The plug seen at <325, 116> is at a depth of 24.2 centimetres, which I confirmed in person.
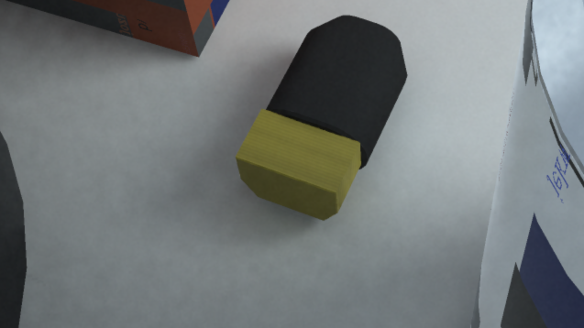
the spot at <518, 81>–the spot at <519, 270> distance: 2.9 centimetres.
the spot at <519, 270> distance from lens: 14.7 centimetres.
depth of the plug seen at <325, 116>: 24.2 centimetres.
